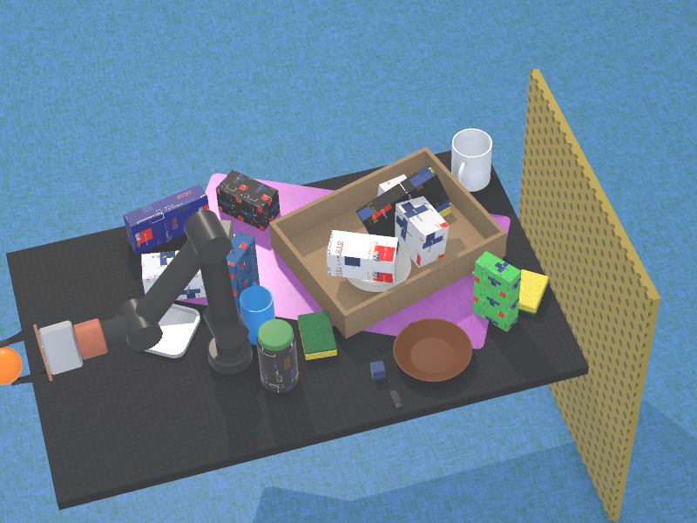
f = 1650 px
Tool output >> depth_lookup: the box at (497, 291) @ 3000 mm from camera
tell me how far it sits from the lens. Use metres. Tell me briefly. 3 meters.
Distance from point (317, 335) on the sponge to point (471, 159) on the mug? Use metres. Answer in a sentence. It comes to 0.48 meters.
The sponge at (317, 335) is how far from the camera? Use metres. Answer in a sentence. That's 3.04 meters.
